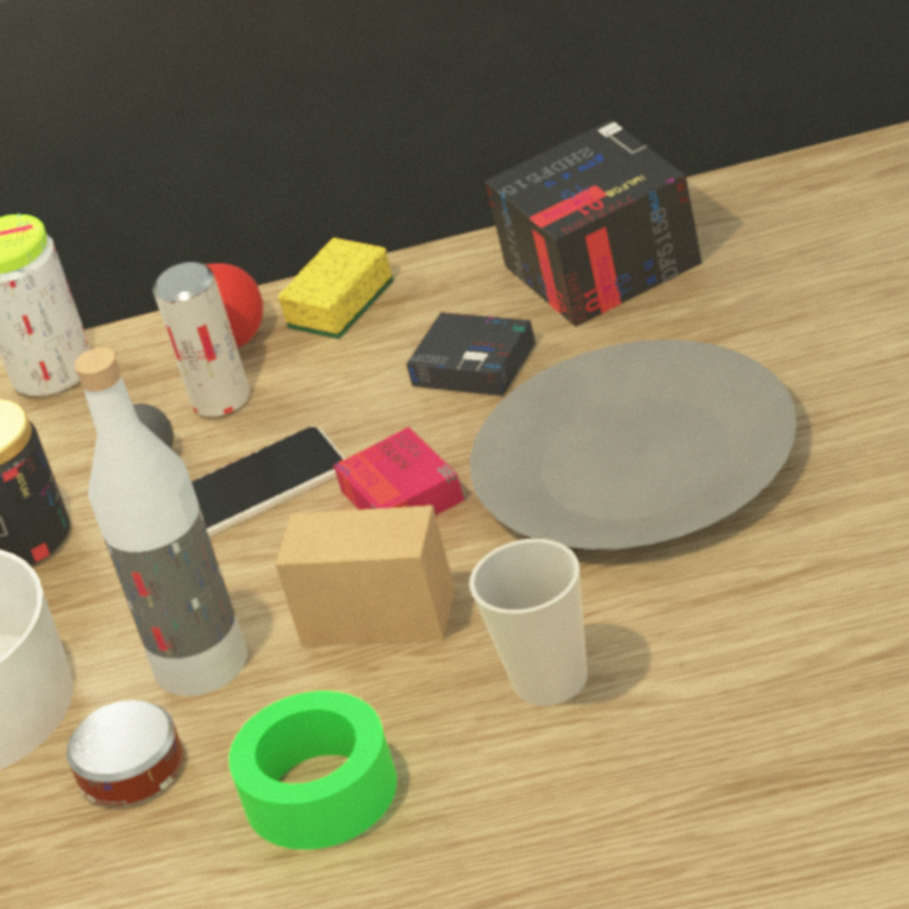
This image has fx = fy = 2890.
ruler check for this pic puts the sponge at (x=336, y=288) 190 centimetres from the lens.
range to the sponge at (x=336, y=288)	190 centimetres
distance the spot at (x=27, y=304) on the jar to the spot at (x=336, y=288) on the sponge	20 centimetres
